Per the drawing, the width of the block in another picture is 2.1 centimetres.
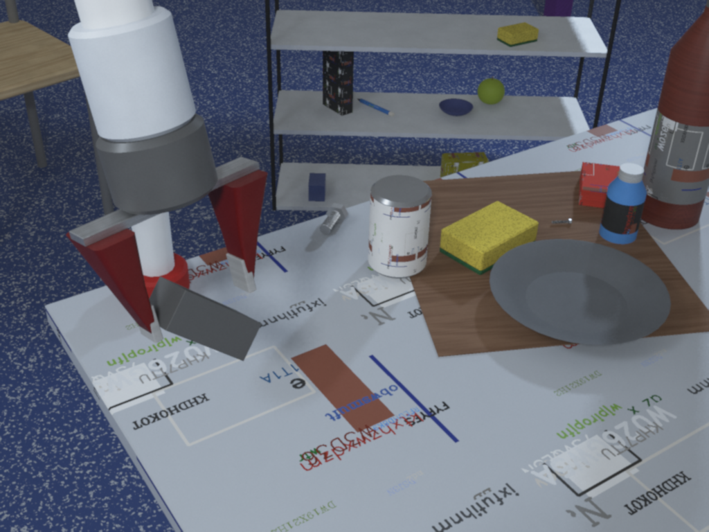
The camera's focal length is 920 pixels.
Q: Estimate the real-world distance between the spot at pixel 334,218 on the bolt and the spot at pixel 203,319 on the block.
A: 61.2 centimetres
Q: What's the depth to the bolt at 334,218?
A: 122.7 centimetres
